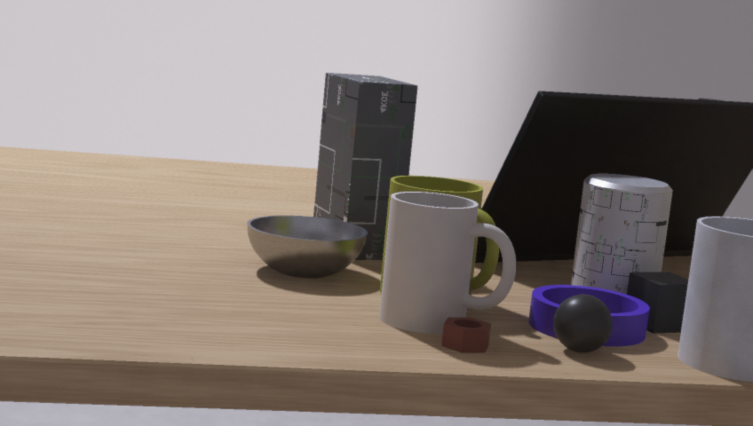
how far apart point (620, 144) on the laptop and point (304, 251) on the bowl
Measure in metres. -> 0.328 m
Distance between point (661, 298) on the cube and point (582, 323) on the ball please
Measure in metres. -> 0.121 m
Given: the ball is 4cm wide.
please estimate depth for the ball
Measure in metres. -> 0.812 m
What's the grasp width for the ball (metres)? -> 0.04 m
